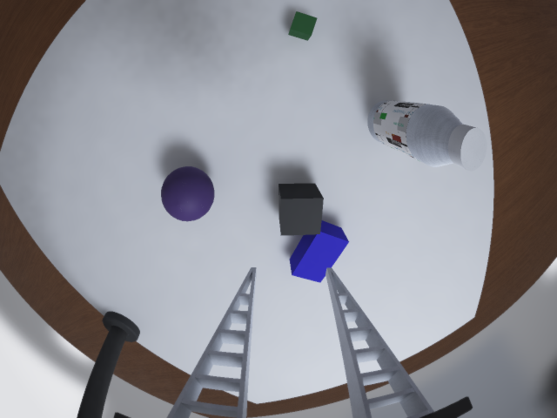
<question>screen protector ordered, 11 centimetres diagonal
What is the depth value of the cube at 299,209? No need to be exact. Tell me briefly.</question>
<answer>Looks like 22 centimetres.</answer>
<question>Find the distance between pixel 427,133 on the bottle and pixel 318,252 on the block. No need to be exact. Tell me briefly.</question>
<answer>Approximately 18 centimetres.</answer>
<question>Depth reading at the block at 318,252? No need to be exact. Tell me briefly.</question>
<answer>About 26 centimetres from the camera.</answer>
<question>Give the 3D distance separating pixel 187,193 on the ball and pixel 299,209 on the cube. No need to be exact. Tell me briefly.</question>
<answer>It's about 11 centimetres.</answer>
